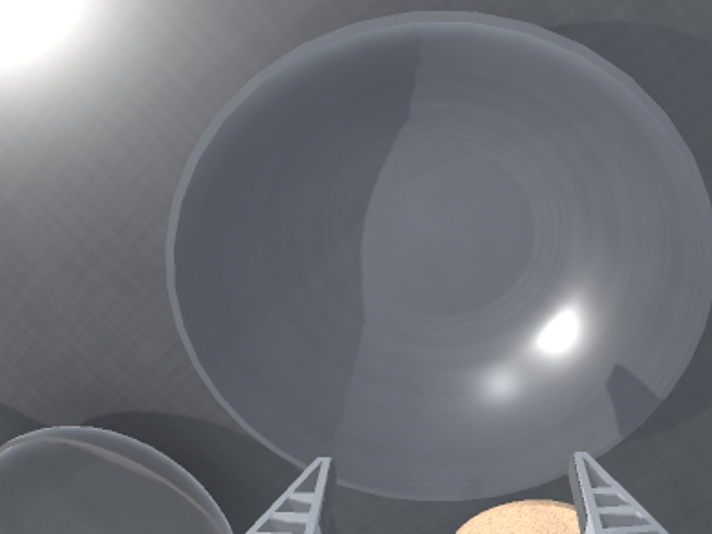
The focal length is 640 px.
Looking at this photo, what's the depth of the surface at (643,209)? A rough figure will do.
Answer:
21 cm
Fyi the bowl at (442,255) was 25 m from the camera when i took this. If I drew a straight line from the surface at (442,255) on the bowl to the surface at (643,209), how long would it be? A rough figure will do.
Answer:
8 cm
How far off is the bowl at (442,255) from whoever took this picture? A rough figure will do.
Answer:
25 m can't be right. It looks like about 25 cm.
